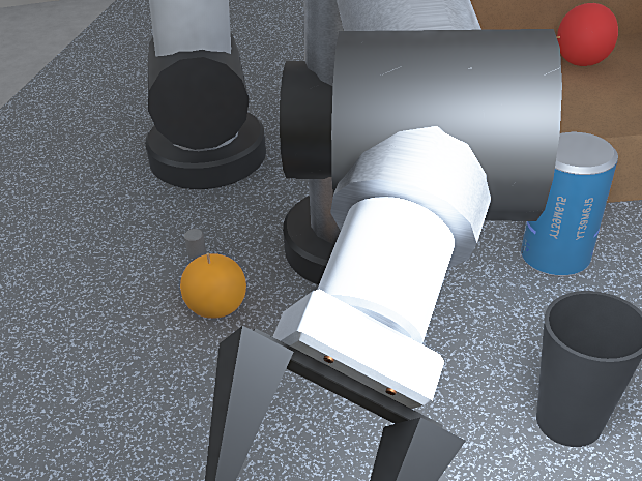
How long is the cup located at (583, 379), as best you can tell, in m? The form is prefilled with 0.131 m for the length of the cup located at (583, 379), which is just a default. About 0.117 m, I think.
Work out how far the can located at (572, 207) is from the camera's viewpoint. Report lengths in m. Maybe 0.672 m.
